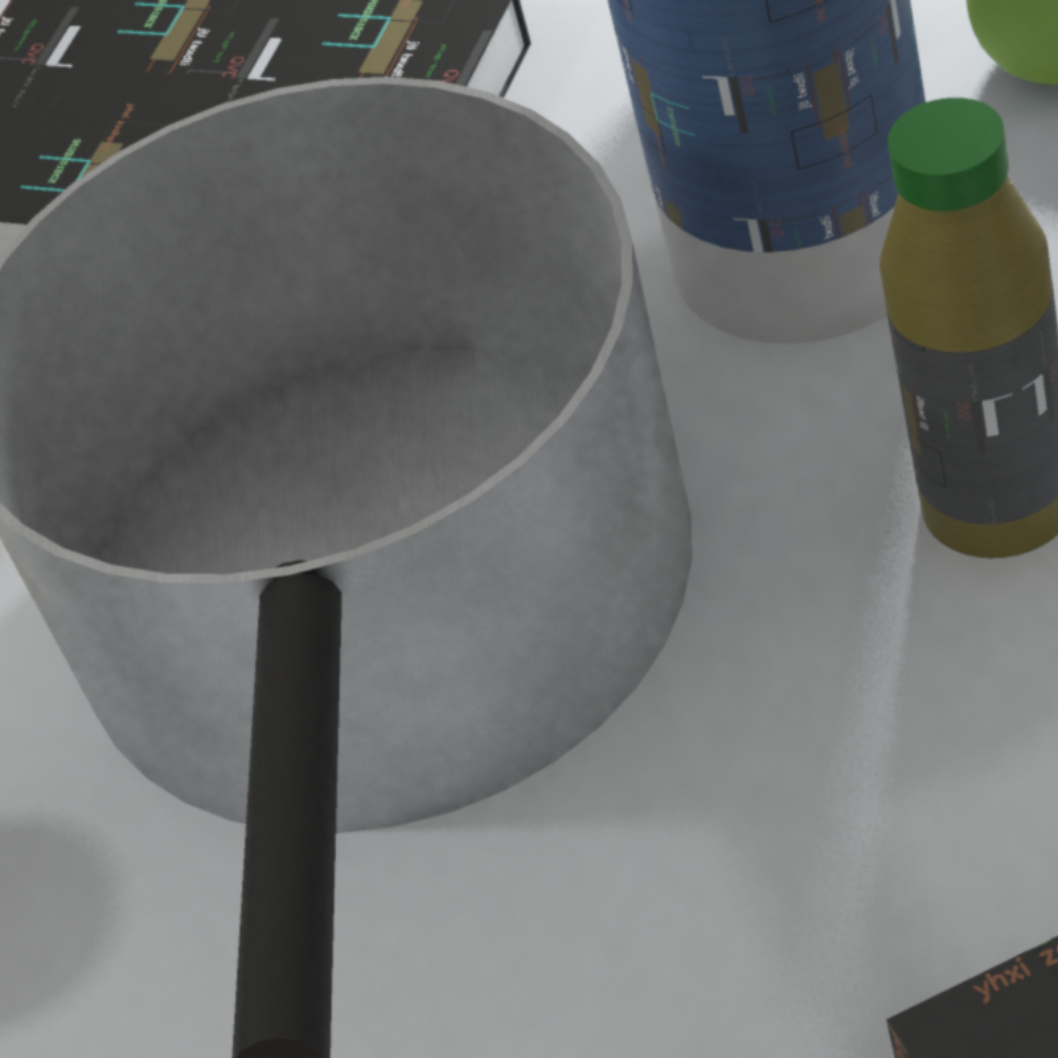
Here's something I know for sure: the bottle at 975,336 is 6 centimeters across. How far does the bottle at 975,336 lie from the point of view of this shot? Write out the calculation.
Actual span = 6.0 cm (as stated)
Edges: (891, 338), (1055, 317)
Span in the image = sqrt((1055 - 891)**2 + (338 - 317)**2) = 165 px
Focal length ~ 3080 px
Distance from the camera = focal length * actual span / span in the image = 3080 * 6.0 / 165 = 112.0 cm
